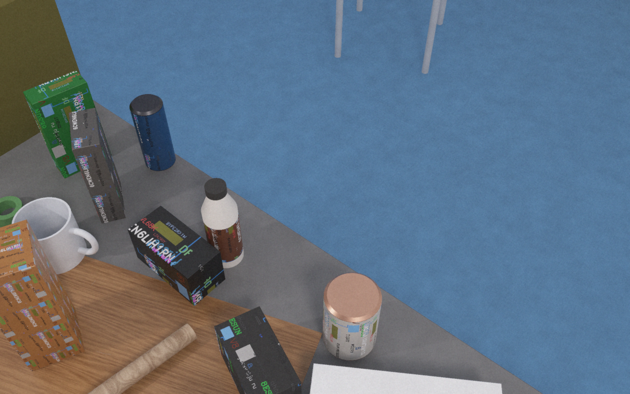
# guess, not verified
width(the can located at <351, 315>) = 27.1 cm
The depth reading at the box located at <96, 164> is 90.3 cm.
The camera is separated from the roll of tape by 101 cm.
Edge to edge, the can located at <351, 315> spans 7.1 cm.
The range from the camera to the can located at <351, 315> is 75.8 cm.
